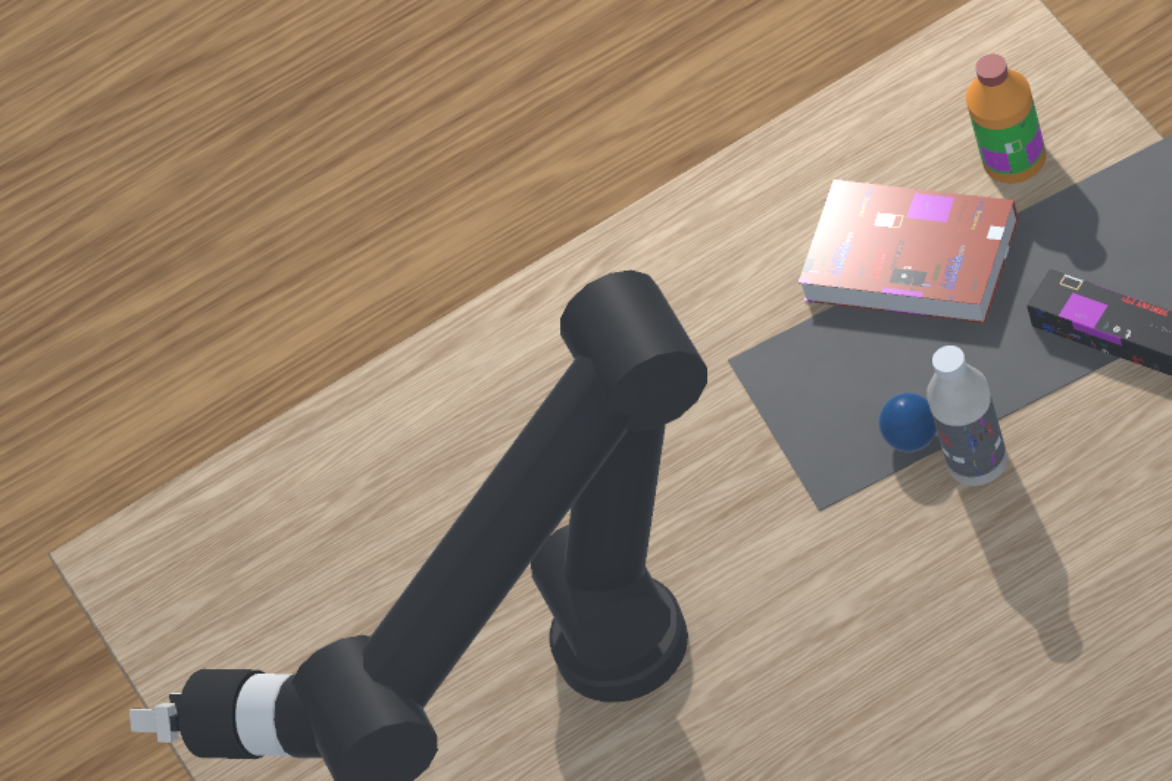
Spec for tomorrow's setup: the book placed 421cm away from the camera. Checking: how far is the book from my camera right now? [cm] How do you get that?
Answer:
Physical span: about 19.1 cm
Endpoints: (814, 239), (1004, 262)
Span in pixels = sqrt((1004 - 814)^2 + (262 - 239)^2) = 191 px
Focal length: about 5160 px
Depth = focal length * physical span / span in pixels = 5160 * 19.1 / 191 = 516.0 cm
